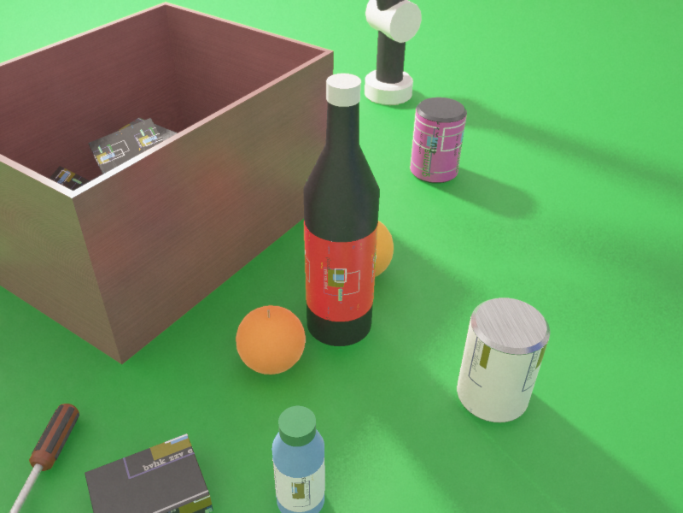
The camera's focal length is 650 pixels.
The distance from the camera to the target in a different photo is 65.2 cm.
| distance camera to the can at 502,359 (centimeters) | 59.8 |
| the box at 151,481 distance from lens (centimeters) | 57.3 |
